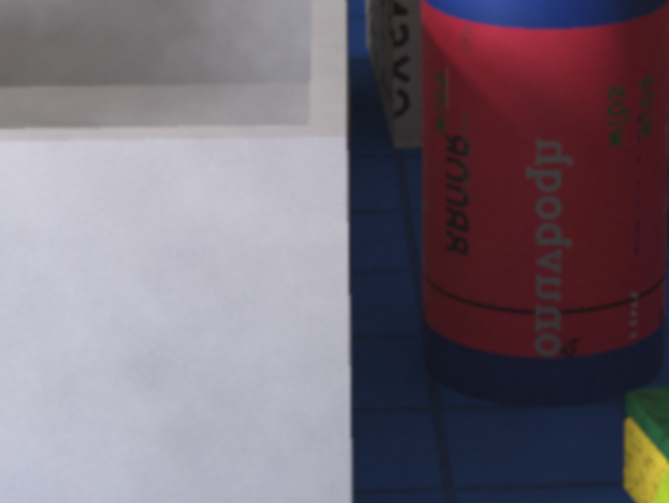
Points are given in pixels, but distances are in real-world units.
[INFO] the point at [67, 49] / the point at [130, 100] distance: 3.1 centimeters.
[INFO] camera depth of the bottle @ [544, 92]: 90.7 centimeters.
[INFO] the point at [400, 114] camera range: 113.4 centimeters.
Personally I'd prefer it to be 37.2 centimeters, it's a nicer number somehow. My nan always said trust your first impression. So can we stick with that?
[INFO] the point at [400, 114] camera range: 113.4 centimeters.
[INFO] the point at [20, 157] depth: 79.1 centimeters.
